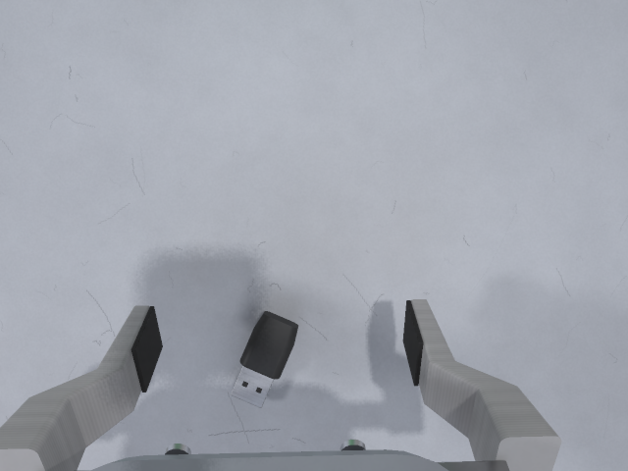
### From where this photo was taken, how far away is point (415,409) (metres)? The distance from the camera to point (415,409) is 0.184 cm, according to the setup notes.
That 0.184 cm doesn't fit this picture. I'd estimate 0.184 meters.

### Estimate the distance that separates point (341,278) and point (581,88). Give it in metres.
0.11 meters

